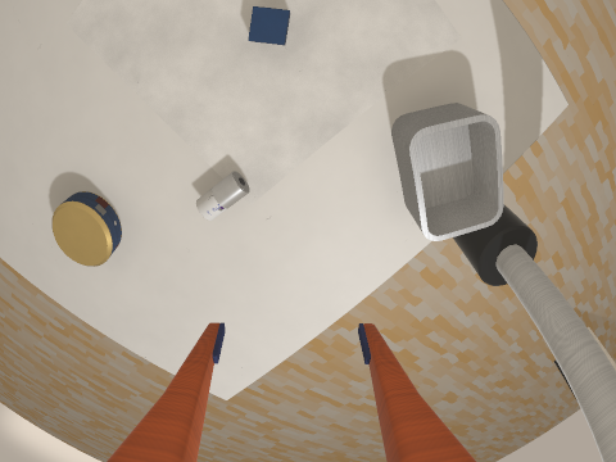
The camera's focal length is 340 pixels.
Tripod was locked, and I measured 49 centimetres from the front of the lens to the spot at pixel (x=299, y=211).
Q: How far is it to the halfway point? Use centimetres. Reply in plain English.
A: That would be 24.5 centimetres.
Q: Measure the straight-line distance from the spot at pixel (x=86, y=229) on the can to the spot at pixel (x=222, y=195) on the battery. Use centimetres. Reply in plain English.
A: I get 22.4 centimetres.
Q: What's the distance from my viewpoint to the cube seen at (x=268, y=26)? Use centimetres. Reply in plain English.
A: 32.9 centimetres.
